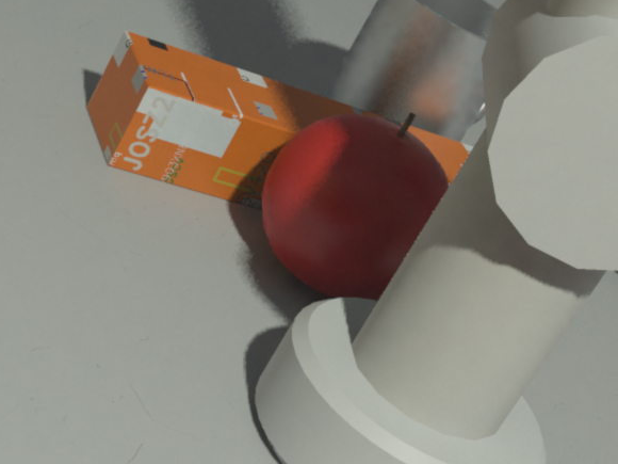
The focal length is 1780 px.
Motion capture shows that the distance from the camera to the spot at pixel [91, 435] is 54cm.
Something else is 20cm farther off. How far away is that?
That would be 74cm.
